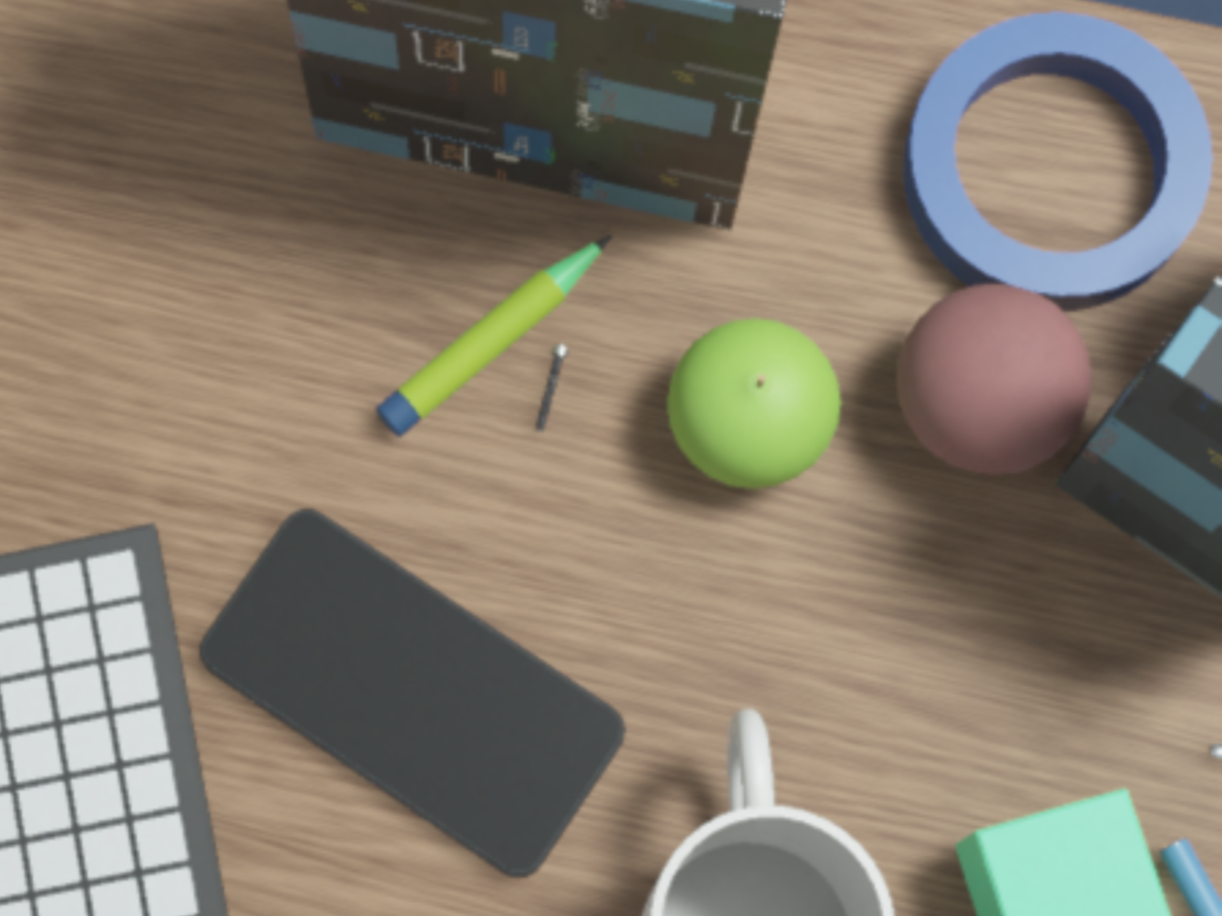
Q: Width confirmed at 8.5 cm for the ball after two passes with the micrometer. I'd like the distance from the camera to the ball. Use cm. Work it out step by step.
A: Actual size: about 8.5 cm (your figure)
Edge pixels: (926, 311), (1060, 445)
Size in the image = sqrt((1060 - 926)^2 + (445 - 311)^2) = 190 px
Focal length: about 2950 px
Depth = focal length * actual size / size in the image = 2950 * 8.5 / 190 = 132.0 cm
